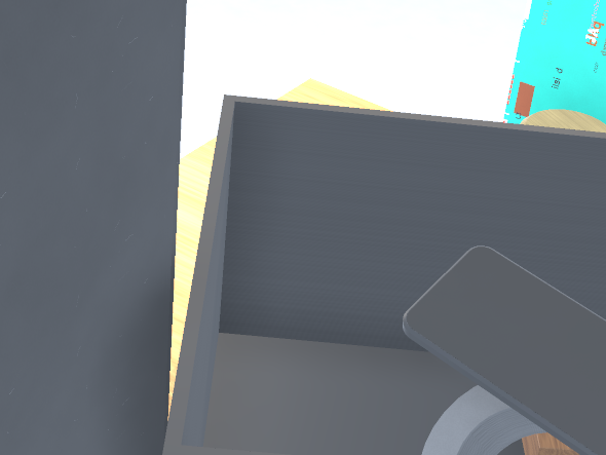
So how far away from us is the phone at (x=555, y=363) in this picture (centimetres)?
69.7 cm.

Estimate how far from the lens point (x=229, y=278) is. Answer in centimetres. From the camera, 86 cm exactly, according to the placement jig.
86 cm.

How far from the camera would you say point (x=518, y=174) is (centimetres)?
81.1 cm.

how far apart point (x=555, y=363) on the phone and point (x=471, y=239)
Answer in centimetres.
15.5 cm.

